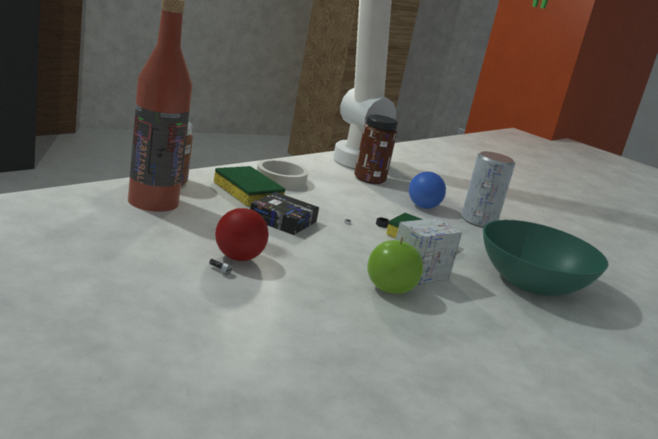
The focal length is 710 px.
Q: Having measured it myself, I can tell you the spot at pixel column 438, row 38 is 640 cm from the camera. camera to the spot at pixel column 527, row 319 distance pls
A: approx. 126.3 cm
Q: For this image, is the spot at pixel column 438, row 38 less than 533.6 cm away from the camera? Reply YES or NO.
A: NO
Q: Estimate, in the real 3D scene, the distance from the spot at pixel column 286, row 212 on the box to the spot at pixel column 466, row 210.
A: approx. 48.4 cm
